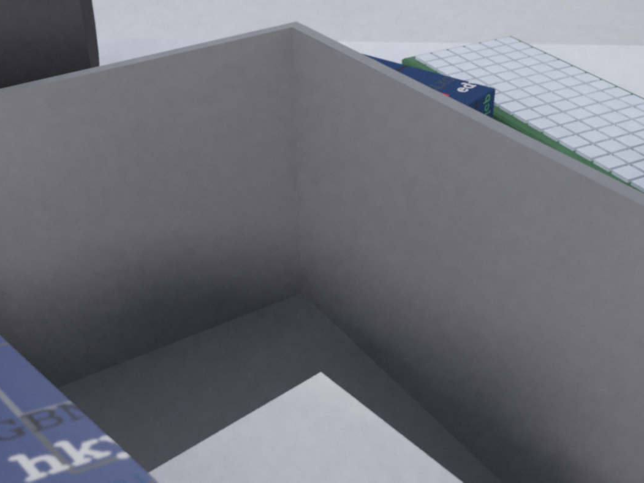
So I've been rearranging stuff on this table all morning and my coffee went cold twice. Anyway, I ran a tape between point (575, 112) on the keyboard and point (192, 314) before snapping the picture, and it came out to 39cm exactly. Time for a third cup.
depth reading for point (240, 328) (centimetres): 48.8
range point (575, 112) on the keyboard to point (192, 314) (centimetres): 39
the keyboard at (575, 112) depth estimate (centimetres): 69.9
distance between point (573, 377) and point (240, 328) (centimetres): 21.8
